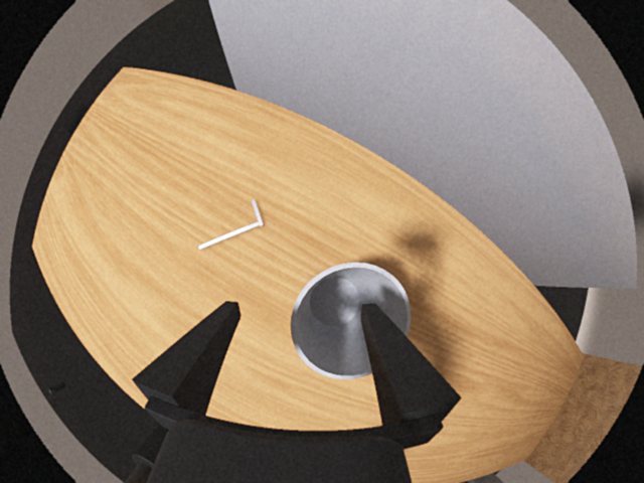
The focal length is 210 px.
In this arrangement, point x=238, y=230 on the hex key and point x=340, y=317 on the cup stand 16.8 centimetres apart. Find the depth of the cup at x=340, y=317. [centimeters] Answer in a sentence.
That's 25.8 centimetres.
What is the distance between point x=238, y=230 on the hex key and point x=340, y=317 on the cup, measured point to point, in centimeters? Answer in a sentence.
It's 16.8 centimetres.
